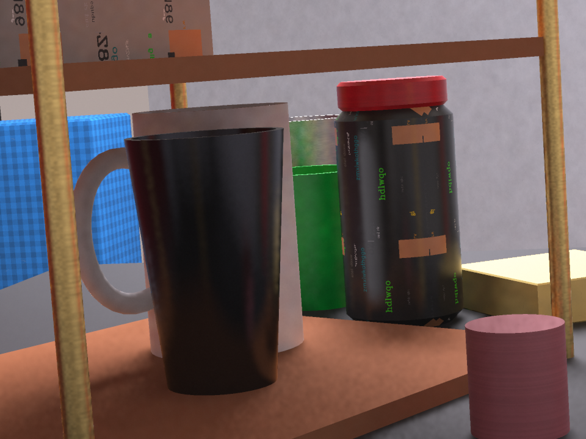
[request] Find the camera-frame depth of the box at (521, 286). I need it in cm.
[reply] 71.7 centimeters
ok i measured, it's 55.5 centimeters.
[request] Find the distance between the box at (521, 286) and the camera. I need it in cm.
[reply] 55.5 centimeters
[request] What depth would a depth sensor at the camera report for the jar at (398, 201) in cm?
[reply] 55.3 centimeters
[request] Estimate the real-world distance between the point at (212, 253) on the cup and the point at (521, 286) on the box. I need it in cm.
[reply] 16.7 centimeters
